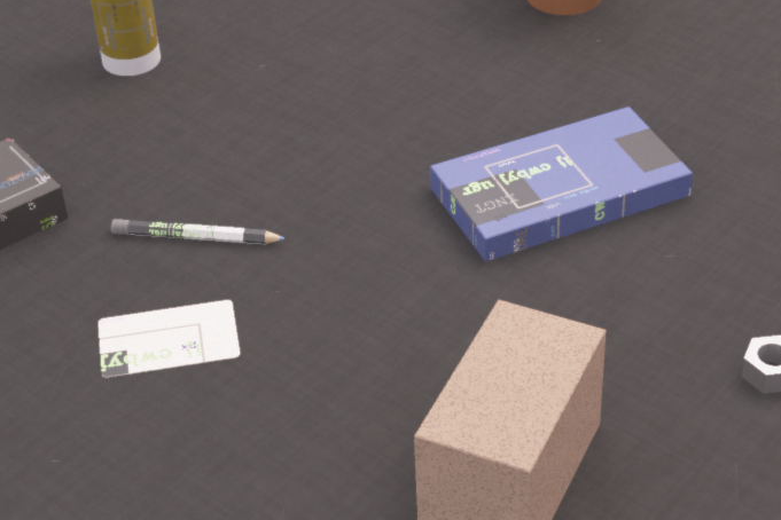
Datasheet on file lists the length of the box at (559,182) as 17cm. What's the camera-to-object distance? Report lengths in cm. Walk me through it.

True span = 17.0 cm (your figure)
Edge pixels: (451, 215), (665, 146)
Span in the image = √((665 − 451)² + (215 − 146)²) = 225 px
Focal length ≈ 1620 px
Depth = focal length × true span / span in the image = 1620 × 17.0 / 225 = 122.4 cm
